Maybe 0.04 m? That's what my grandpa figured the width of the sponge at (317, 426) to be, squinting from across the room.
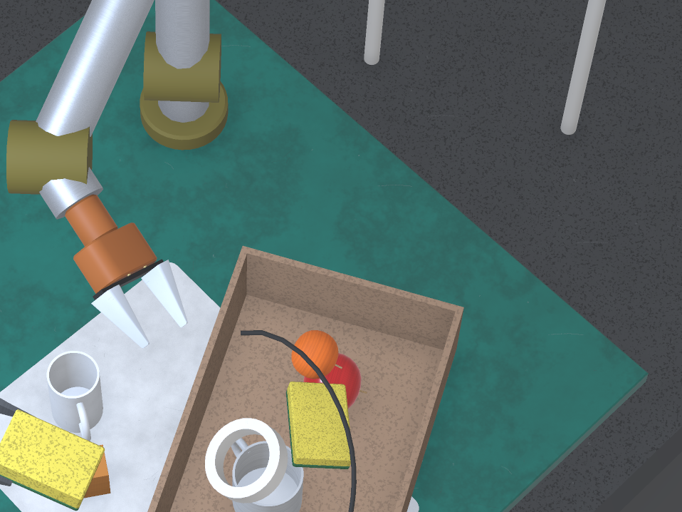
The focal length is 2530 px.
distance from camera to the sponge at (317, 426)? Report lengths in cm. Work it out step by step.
Physical size ≈ 7.0 cm
Endpoints: (289, 428), (342, 423)
Size in the image = √((342 - 289)² + (428 - 423)²) = 53 px
Depth = focal length · physical size / size in the image = 2530 · 7.0 / 53 = 334.2 cm
